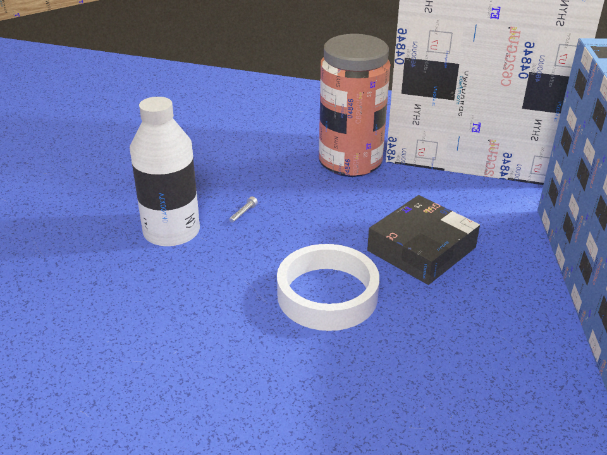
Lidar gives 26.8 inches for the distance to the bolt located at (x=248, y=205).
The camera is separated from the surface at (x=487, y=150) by 28.2 inches.
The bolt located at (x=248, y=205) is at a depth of 26.8 inches.
